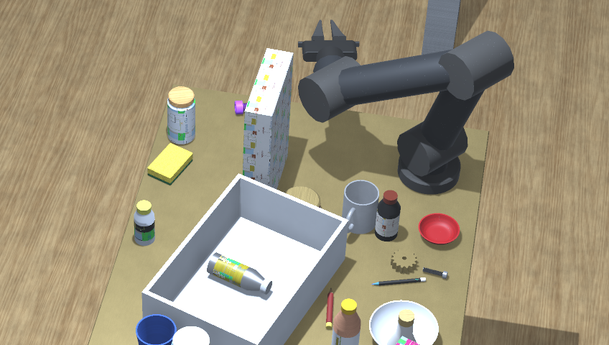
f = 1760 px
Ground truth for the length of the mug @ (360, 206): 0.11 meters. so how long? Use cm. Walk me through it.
True size ≈ 11.0 cm, as given
Answer: 11.0 cm
